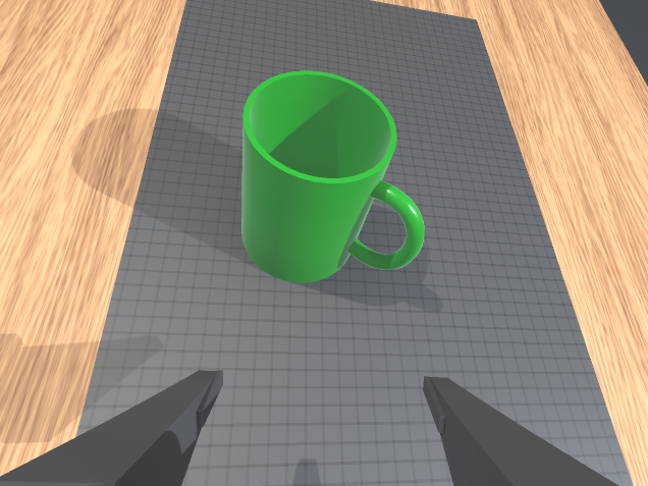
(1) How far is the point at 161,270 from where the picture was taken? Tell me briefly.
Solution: Depth: 27.4cm.
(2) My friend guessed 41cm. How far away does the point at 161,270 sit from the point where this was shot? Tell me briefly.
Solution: 27.4cm or so.
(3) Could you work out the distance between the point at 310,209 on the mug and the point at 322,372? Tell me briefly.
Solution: ~10.1cm
